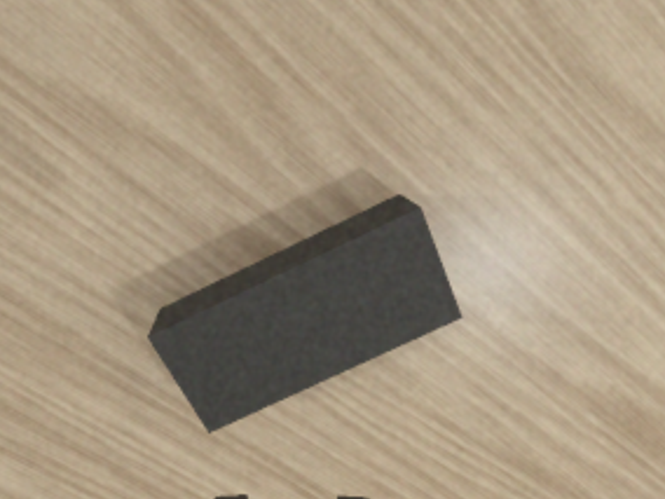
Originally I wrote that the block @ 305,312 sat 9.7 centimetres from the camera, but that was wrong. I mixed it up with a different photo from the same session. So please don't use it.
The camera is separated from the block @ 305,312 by 23.2 centimetres.
